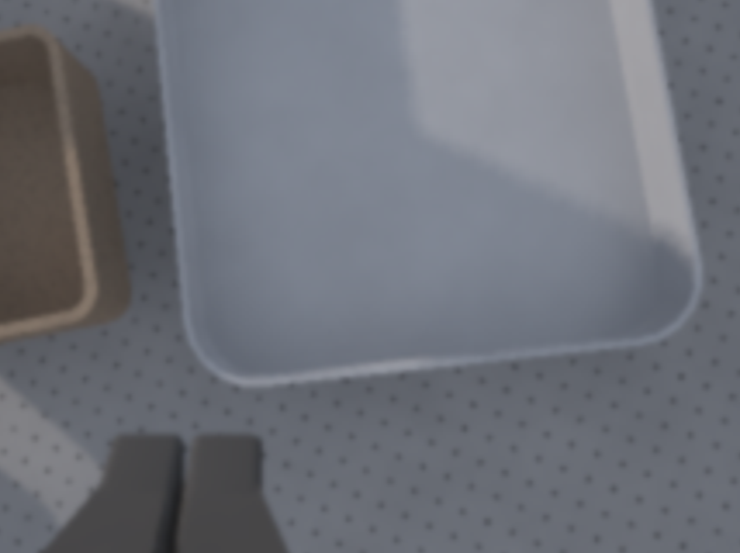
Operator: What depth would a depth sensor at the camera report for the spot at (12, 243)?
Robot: approx. 407 mm
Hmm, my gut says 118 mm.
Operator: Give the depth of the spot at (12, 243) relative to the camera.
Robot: approx. 407 mm
